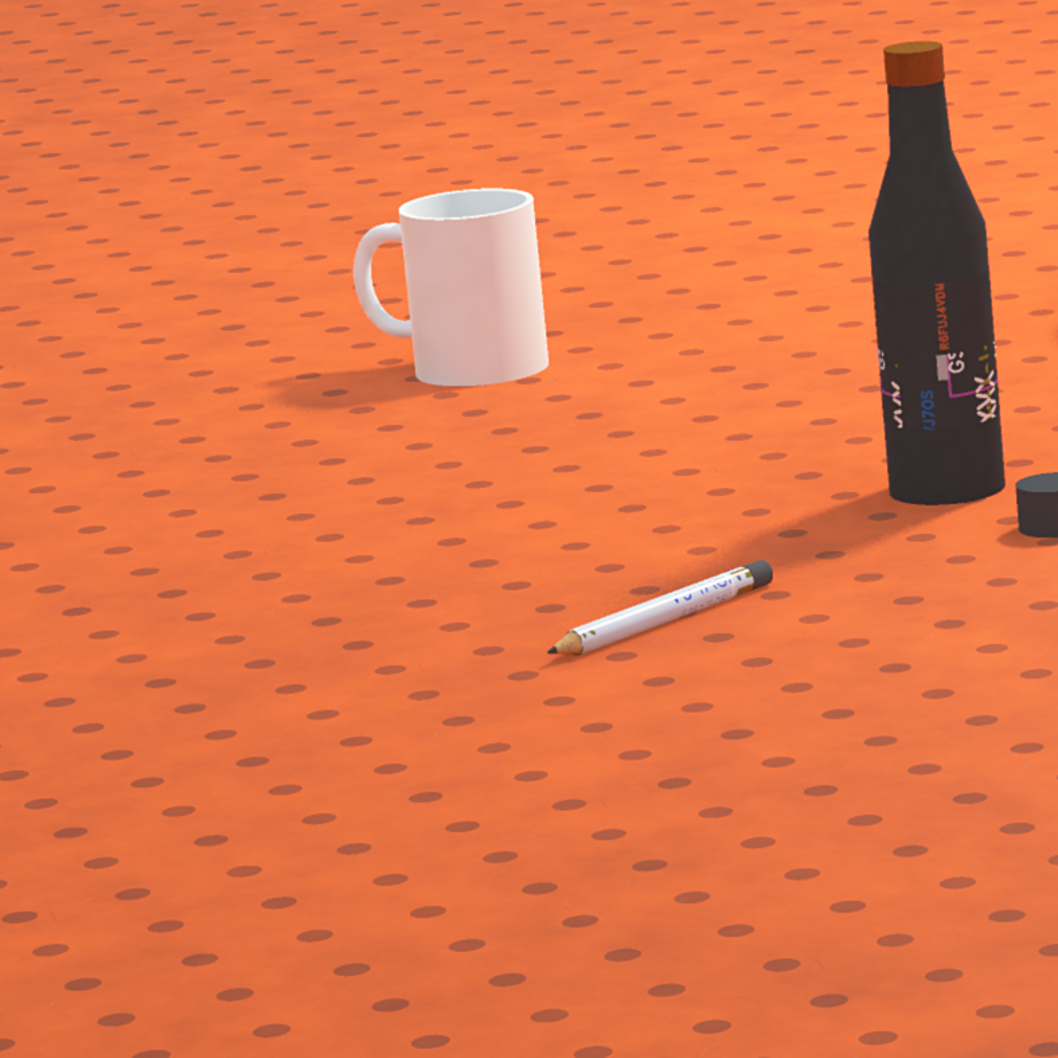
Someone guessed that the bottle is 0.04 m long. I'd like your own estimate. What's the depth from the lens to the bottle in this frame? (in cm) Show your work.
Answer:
Actual span ≈ 23.6 cm
Opposite edges: (912, 41), (948, 502)
Span in pixels = √((948 − 912)² + (502 − 41)²) = 462 px
Focal length ≈ 5880 px
Depth = focal length × actual span ÷ span in pixels = 5880 × 23.6 ÷ 462 = 300.4 cm
